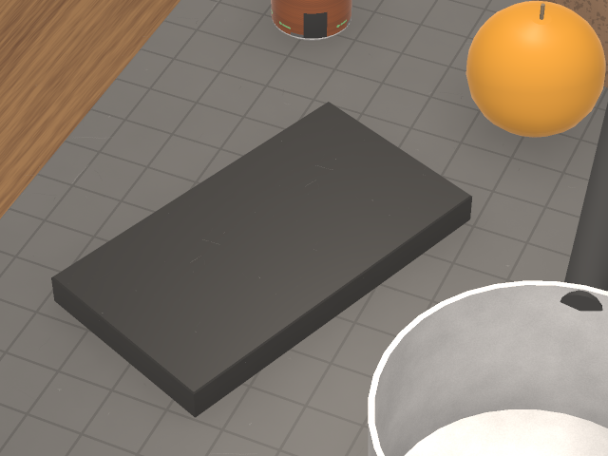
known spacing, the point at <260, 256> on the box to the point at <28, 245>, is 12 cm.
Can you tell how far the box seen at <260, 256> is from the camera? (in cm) 88 cm.
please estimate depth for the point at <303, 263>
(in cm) 87 cm.
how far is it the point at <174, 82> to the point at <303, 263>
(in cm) 17 cm.
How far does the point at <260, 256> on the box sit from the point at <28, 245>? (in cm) 12 cm.
